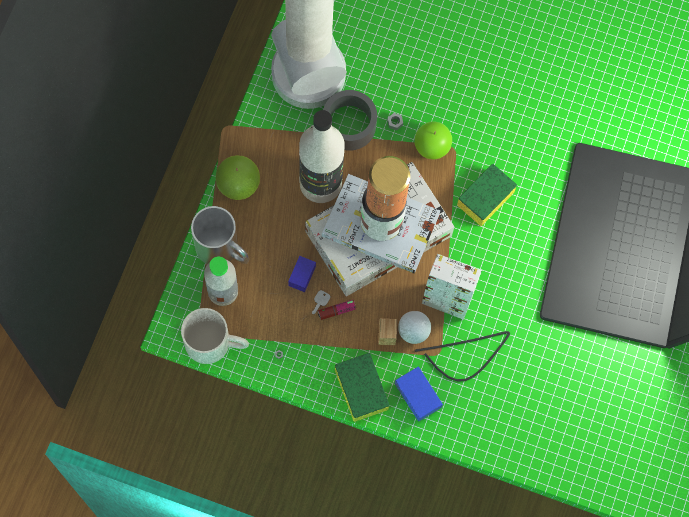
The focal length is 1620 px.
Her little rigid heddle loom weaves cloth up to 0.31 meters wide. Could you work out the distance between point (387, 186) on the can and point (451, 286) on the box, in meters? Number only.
0.22
